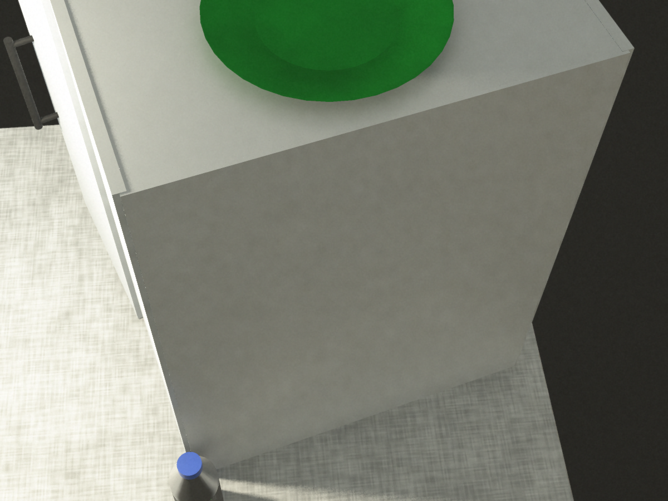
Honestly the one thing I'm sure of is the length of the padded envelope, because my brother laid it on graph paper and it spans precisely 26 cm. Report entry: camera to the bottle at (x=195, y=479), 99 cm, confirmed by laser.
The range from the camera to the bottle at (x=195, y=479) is 99 cm.
